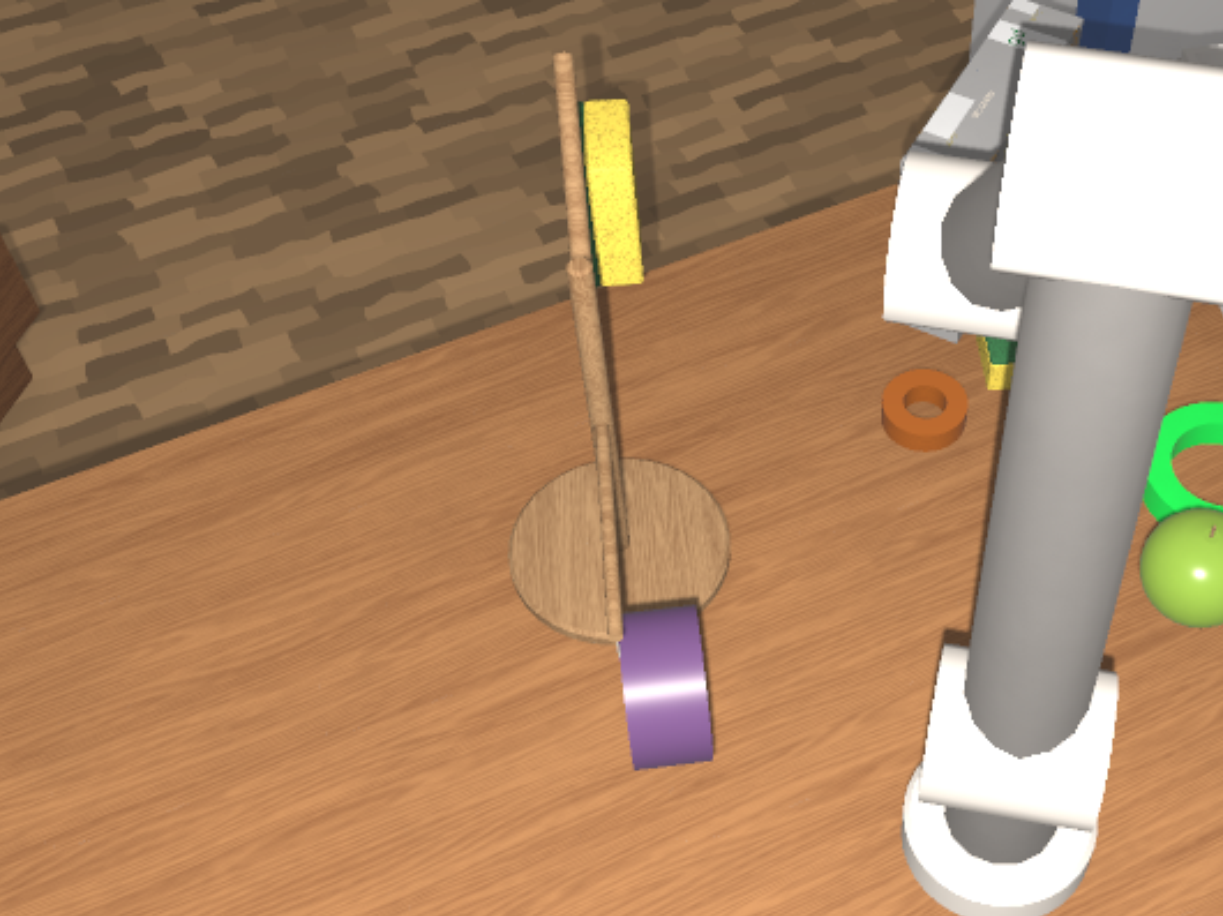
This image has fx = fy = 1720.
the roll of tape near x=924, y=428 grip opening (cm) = 6
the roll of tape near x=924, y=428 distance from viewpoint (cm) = 125
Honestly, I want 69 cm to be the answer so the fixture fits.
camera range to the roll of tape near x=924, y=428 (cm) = 125
